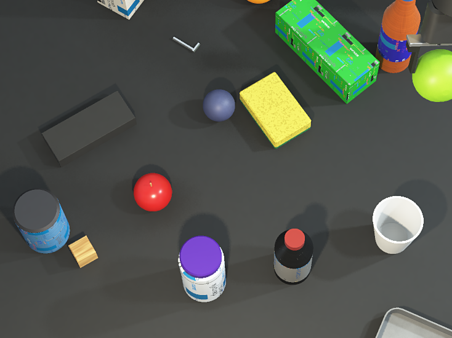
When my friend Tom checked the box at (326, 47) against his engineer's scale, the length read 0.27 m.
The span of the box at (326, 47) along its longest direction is 0.27 m.
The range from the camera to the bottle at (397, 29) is 2.49 m.
